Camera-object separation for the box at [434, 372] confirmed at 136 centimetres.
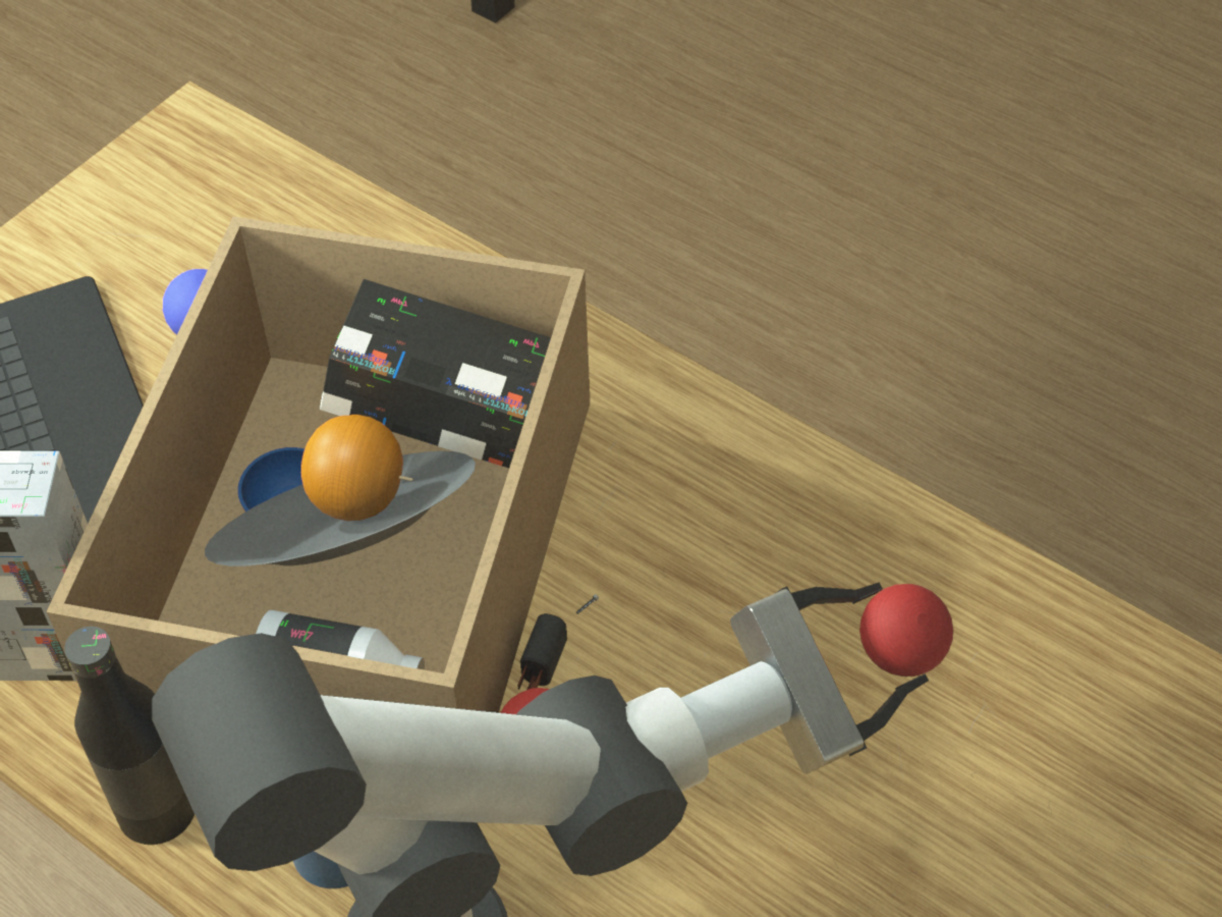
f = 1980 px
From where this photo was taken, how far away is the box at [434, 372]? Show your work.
Distance from the camera ≈ 136.0 cm, as given
So the depth is 136.0 cm.
